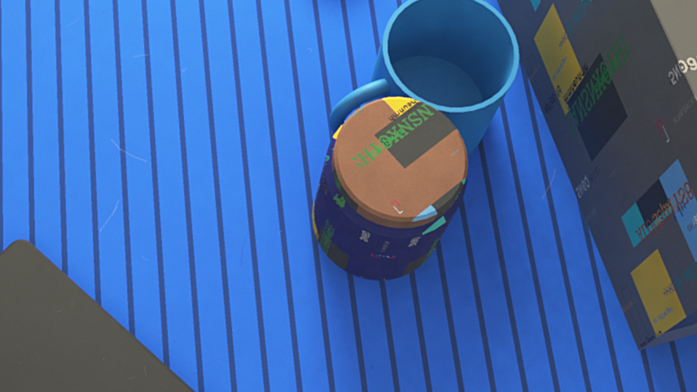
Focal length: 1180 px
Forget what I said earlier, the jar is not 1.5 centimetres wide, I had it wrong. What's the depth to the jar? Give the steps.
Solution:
True size ≈ 8.1 cm
Edges: (322, 170), (457, 208)
Size in the image = √((457 − 322)² + (208 − 170)²) = 140 px
Depth = focal length × true size / size in the image = 1180 × 8.1 / 140 = 68.3 cm
